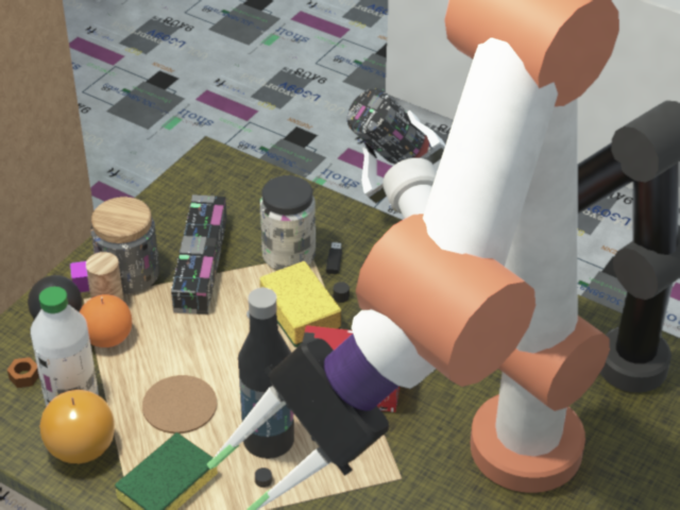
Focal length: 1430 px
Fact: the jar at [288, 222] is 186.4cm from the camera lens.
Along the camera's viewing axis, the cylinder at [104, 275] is 181.5cm out.
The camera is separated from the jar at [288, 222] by 186.4cm.
